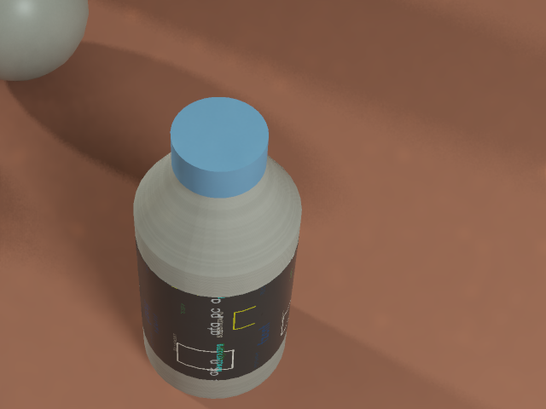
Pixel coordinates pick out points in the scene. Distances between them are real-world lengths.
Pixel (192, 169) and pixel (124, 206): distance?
It comes to 14.5 centimetres.
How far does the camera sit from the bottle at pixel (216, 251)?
It's roughly 34 centimetres from the lens.
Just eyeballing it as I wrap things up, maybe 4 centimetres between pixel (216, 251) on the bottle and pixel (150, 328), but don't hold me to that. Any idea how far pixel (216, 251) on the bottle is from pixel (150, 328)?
I'd say 6.7 centimetres.
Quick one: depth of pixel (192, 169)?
It's roughly 32.3 centimetres from the lens.
